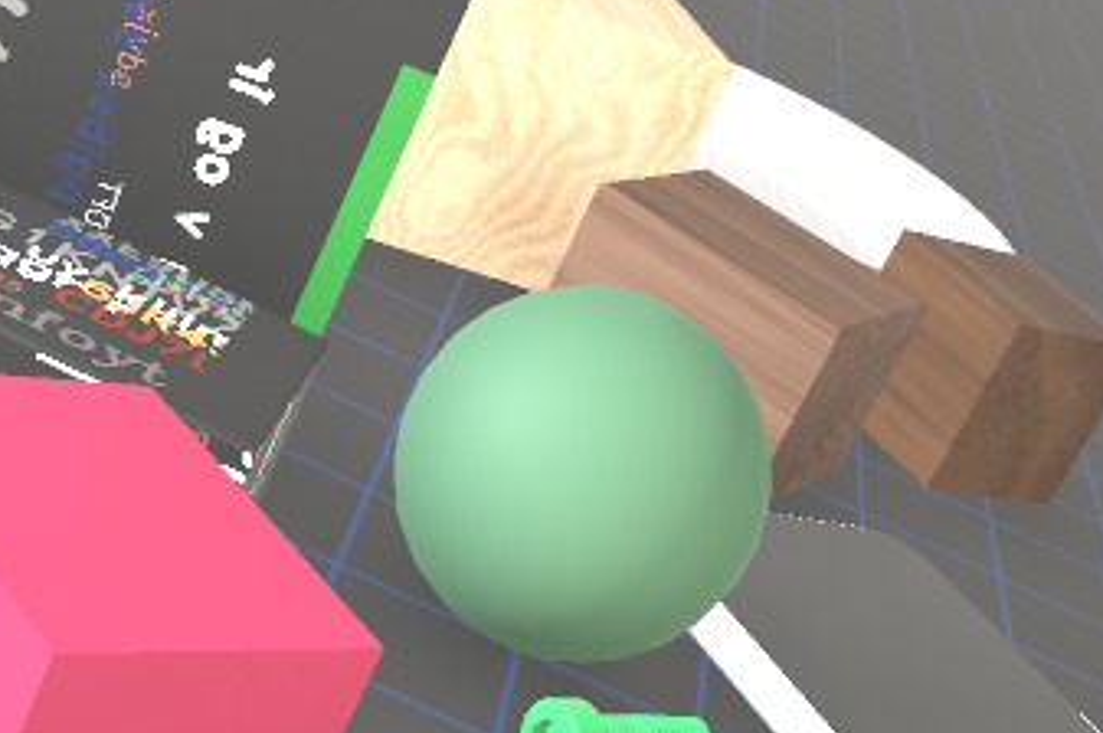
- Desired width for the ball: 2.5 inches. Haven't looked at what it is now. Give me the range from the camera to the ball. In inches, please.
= 13.7
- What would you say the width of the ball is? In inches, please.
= 2.2
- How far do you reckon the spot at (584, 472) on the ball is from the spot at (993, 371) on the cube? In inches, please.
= 7.6
